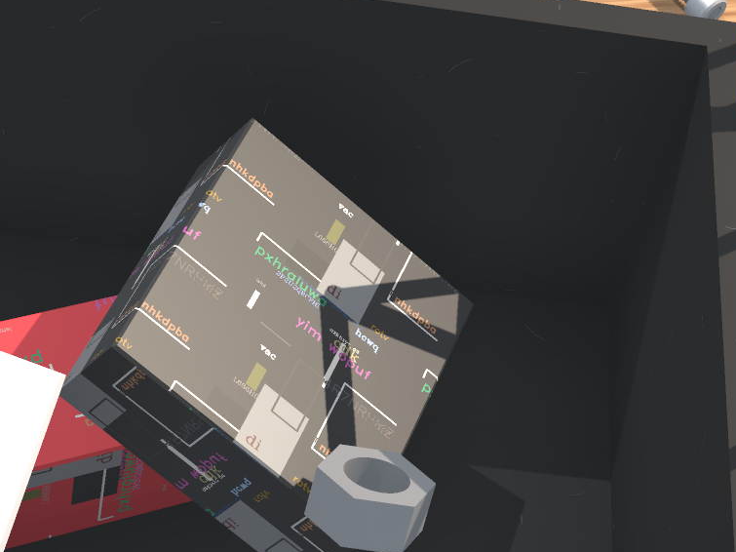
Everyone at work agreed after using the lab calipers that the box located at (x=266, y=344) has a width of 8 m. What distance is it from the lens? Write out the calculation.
8 m can't be right, so I'll go by the picture.
Actual size ~ 8.3 cm
Opposite edges: (147, 250), (403, 451)
Apparent size = sqrt((403 - 147)**2 + (451 - 250)**2) = 325 px
Focal length ~ 2540 px
Distance from the camera = focal length * actual size / apparent size = 2540 * 8.3 / 325 = 64.9 cm
